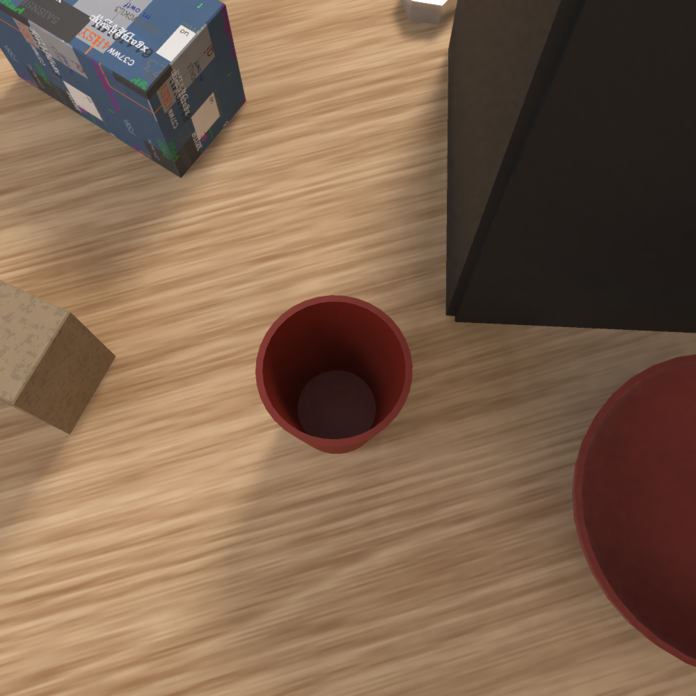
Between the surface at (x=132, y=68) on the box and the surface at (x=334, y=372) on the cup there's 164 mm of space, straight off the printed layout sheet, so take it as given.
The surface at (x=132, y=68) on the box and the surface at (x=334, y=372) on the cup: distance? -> 164 mm.
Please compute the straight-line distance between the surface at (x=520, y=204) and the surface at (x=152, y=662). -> Approximately 244 mm.
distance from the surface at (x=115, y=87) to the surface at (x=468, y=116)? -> Approximately 161 mm.
